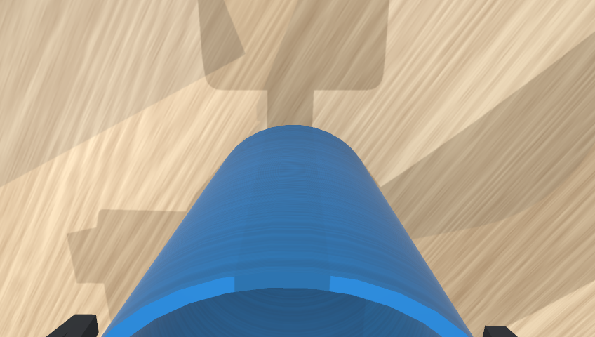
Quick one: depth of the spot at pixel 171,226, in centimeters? 18.4 cm
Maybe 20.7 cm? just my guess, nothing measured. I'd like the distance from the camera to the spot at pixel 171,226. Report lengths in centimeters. 18.4 cm
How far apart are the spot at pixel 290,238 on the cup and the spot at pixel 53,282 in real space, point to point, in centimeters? 15.1 cm
